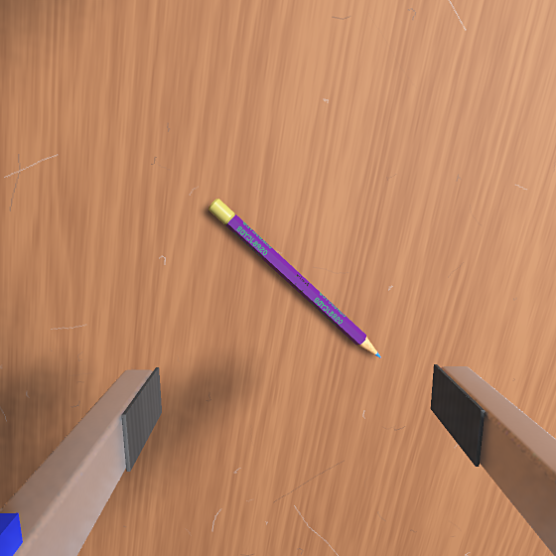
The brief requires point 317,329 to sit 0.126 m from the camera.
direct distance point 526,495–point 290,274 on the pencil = 0.146 m
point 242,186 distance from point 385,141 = 0.079 m
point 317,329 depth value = 0.223 m
